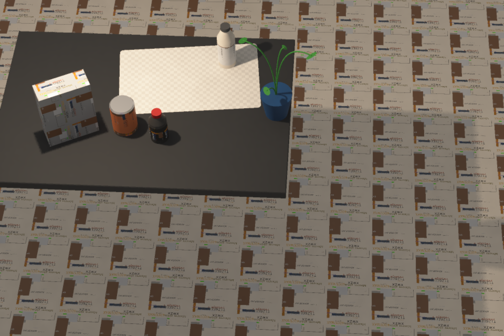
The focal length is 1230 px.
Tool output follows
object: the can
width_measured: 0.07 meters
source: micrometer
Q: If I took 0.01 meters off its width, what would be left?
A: 0.06 meters
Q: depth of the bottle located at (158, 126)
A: around 3.47 meters
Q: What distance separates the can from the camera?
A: around 3.47 meters
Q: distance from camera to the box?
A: around 3.44 meters
